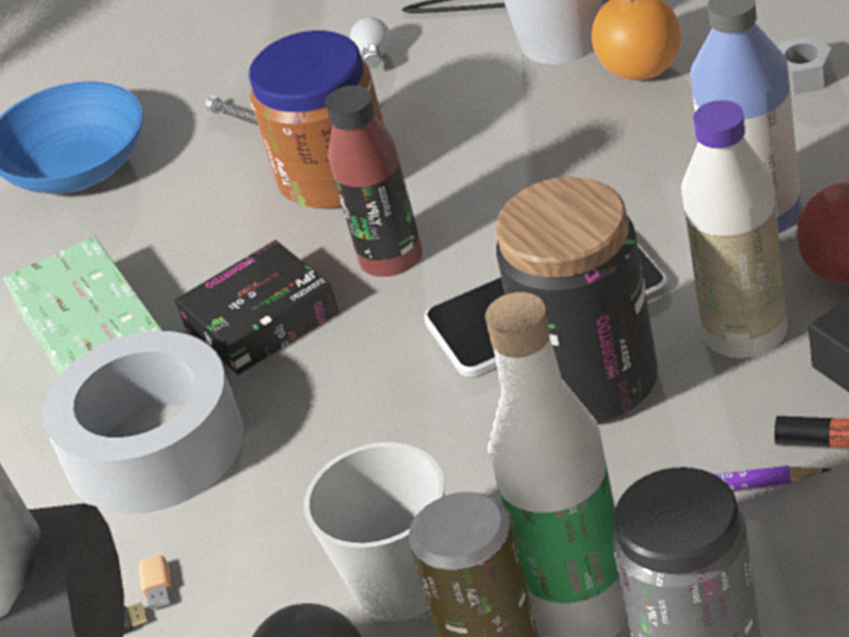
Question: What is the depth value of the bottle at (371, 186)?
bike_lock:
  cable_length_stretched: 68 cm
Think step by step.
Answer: Actual span ≈ 4.4 cm
Edges: (338, 189), (402, 172)
Span in the image = √((402 − 338)² + (189 − 172)²) = 66 px
Focal length ≈ 2160 px
Depth = focal length × actual span ÷ span in the image = 2160 × 4.4 ÷ 66 = 144.0 cm
